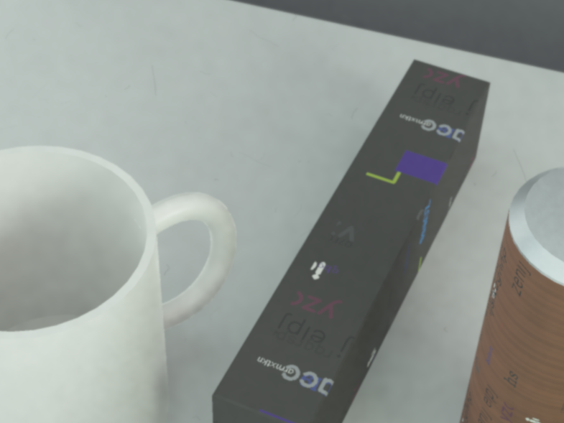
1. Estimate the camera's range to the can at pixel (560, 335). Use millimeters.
373 mm
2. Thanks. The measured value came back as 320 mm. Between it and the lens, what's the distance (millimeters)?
320 mm
